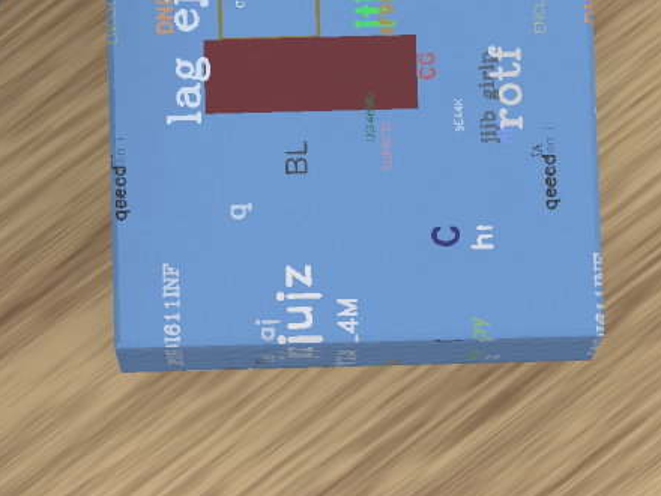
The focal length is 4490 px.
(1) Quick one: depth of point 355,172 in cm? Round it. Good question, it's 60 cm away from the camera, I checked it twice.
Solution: That's given as 60 cm.
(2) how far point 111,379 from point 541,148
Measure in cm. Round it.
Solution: Straight line: 7 cm.
